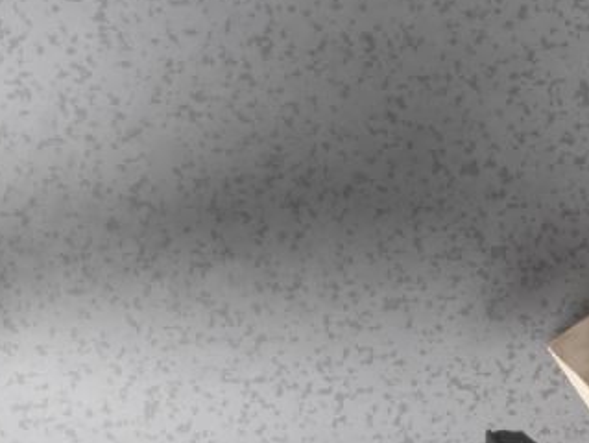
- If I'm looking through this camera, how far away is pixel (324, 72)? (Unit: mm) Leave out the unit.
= 168
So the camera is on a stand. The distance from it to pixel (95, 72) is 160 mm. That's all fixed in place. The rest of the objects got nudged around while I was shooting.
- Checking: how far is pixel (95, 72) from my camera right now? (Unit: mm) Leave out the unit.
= 160
